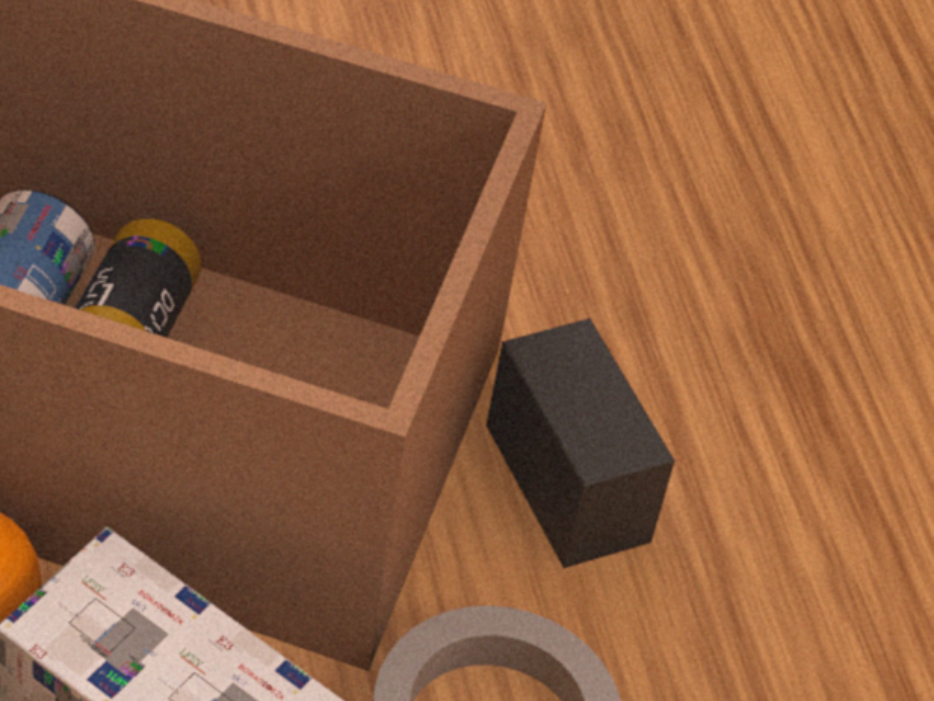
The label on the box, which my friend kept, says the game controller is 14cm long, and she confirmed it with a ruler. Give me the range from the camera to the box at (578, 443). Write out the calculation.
True span ≈ 10.9 cm
Edge pixels: (522, 336), (636, 546)
Span in pixels = √((636 − 522)² + (546 − 336)²) = 239 px
Focal length ≈ 2600 px
Depth = focal length × true span / span in pixels = 2600 × 10.9 / 239 = 118.6 cm
